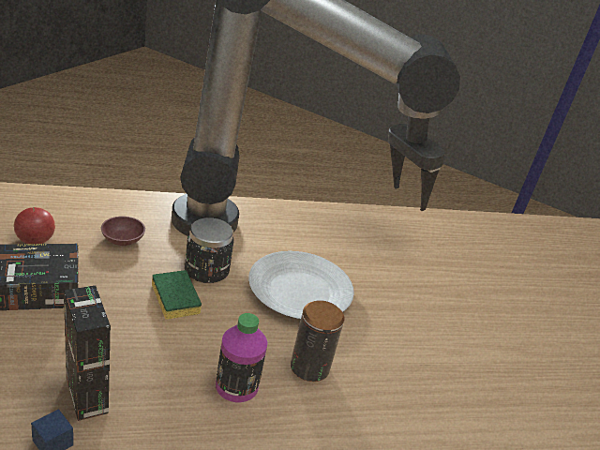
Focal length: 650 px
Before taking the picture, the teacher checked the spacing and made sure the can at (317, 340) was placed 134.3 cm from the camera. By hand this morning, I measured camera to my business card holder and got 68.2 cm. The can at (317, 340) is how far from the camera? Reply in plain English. Along the camera's viewing axis, the can at (317, 340) is 134.3 cm out.
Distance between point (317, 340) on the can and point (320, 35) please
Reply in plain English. From point (317, 340) on the can to point (320, 35) it is 69.7 cm.
